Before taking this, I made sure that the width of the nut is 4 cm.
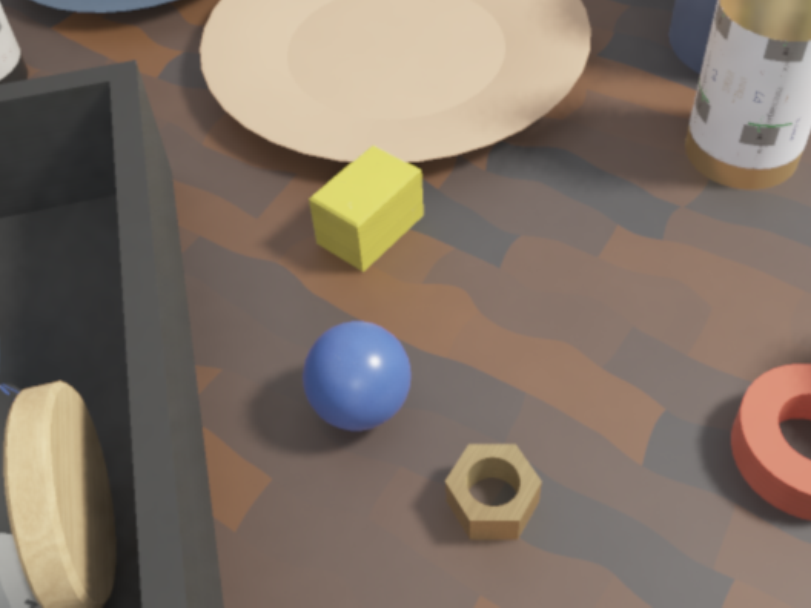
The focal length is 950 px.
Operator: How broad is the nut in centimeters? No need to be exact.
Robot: 4 cm
